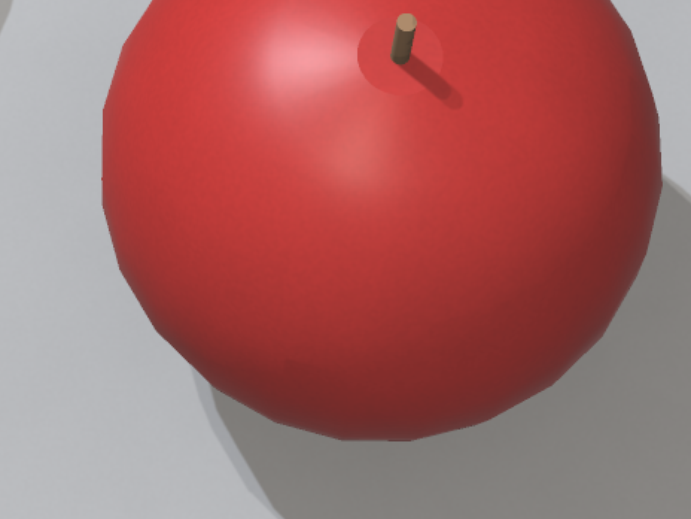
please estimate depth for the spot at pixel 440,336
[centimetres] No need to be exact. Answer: Roughly 43 centimetres from the viewpoint.
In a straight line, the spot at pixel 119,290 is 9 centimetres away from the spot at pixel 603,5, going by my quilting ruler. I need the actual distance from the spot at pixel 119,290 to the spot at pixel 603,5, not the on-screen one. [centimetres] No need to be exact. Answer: It comes to 9 centimetres.
